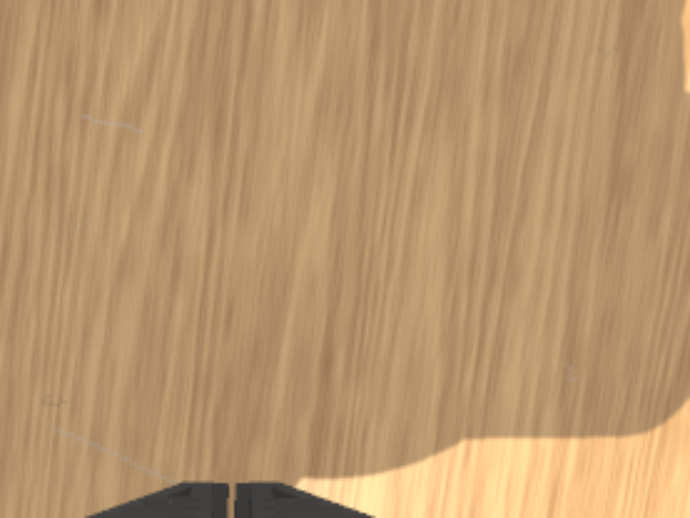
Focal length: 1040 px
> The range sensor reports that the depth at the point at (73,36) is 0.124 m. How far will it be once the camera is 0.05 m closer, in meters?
0.074 m
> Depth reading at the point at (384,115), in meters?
Approximately 0.13 m
